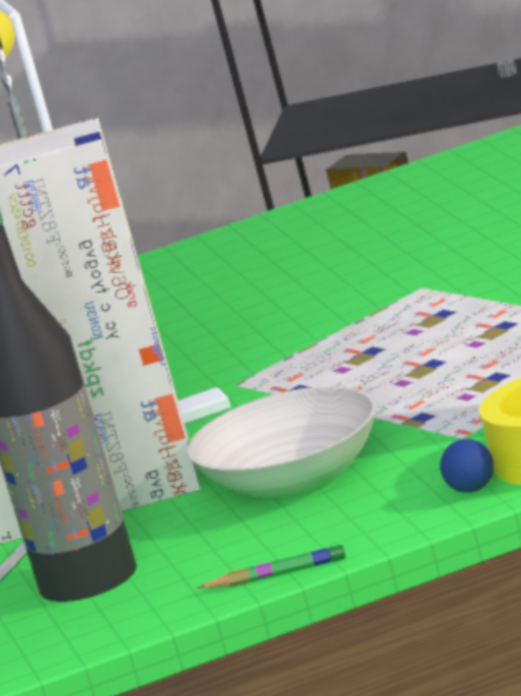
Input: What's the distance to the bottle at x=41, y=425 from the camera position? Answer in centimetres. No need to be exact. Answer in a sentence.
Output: The depth is 244 cm.
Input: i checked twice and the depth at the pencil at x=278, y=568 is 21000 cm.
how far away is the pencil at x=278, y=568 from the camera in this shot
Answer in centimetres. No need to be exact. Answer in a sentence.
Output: Roughly 243 cm. The 21000 cm figure must have the wrong number or unit.
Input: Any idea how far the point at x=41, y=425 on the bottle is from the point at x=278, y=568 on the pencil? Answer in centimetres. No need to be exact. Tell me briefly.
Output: About 20 cm, straight-line.
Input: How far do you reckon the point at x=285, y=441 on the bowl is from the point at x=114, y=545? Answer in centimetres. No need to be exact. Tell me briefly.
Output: 21 cm
